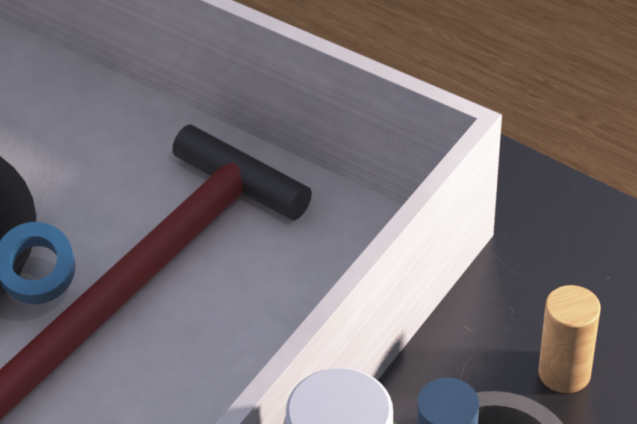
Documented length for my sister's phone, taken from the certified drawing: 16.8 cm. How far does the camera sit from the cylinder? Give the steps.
Physical size ≈ 3.4 cm
Endpoints: (542, 336), (595, 342)
Size in pixels = √((595 - 542)² + (342 - 336)²) = 53 px
Focal length ≈ 1710 px
Distance from the camera = focal length × physical size / size in pixels = 1710 × 3.4 / 53 = 109.7 cm
